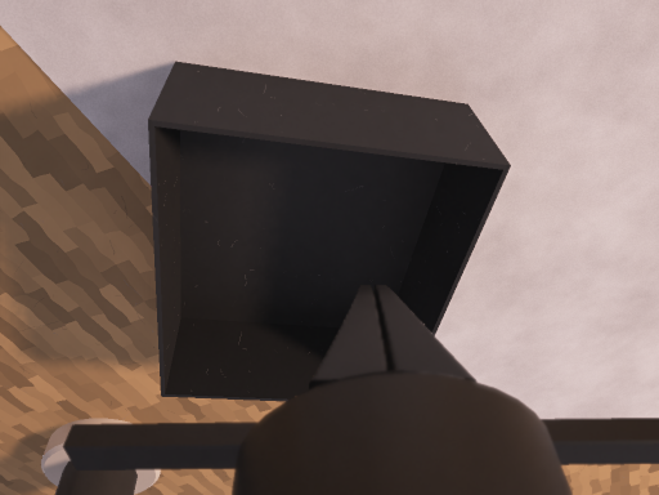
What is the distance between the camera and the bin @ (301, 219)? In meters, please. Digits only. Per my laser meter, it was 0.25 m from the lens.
0.25

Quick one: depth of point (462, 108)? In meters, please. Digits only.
0.215

